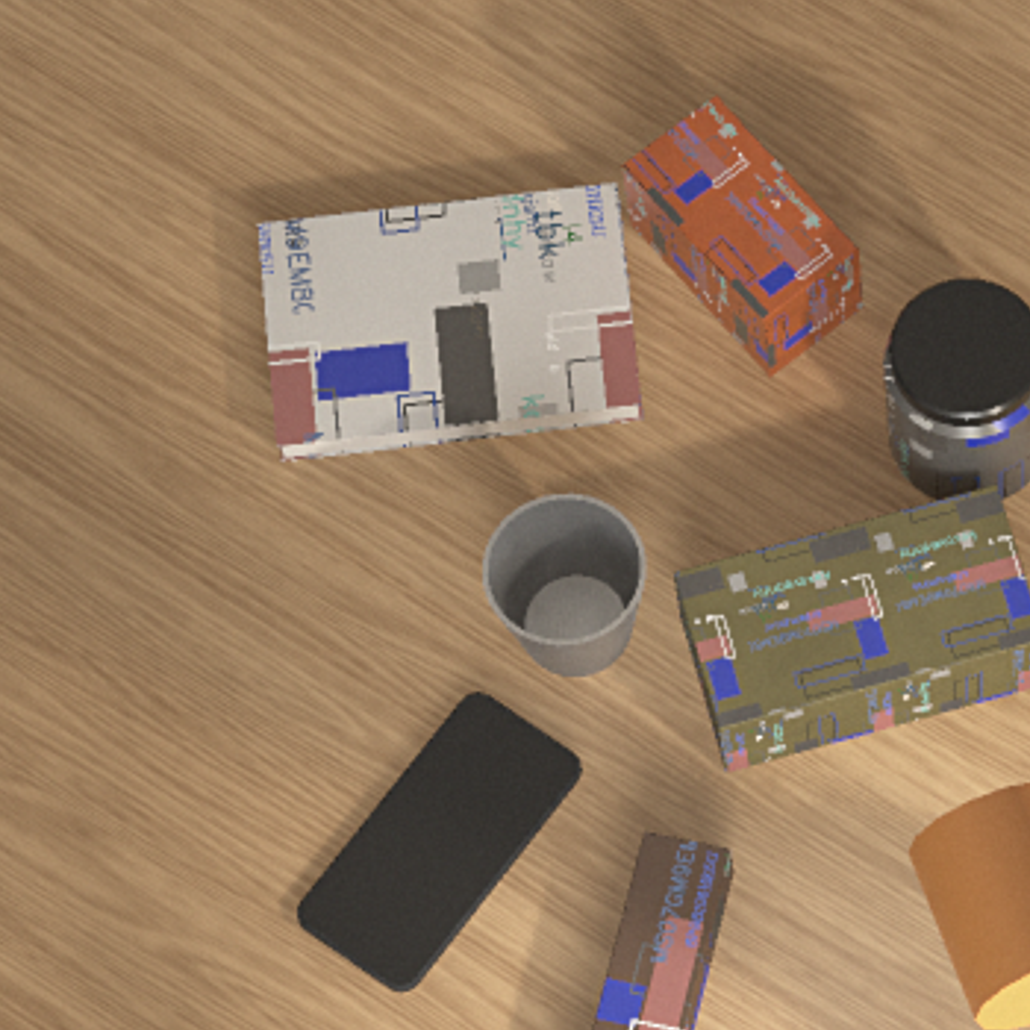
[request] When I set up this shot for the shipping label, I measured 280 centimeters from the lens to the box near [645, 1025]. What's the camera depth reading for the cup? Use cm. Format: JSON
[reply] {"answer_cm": 293}
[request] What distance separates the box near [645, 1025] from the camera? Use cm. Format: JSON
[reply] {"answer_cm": 280}
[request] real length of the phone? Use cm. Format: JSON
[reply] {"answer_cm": 16}
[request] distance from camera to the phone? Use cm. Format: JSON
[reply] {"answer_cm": 287}
